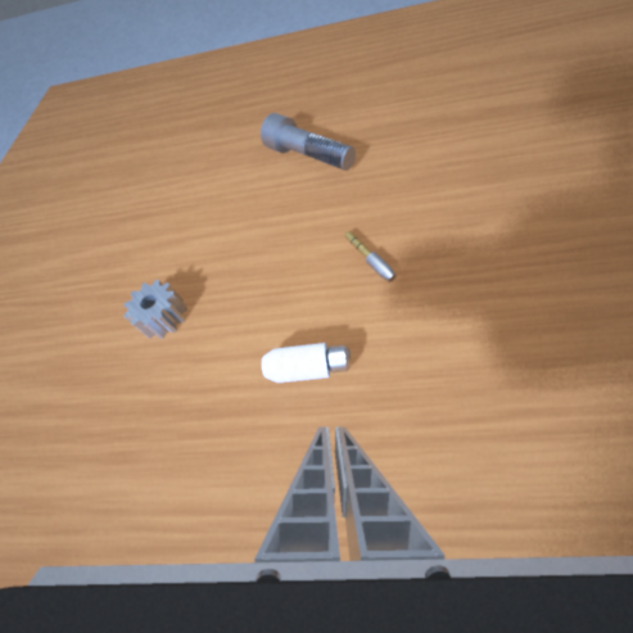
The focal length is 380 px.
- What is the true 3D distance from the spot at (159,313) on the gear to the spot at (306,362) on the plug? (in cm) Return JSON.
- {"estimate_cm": 11.3}
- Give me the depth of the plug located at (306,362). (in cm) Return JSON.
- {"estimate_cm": 22.8}
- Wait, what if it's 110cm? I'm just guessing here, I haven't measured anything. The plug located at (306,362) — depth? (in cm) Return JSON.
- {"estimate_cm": 22.8}
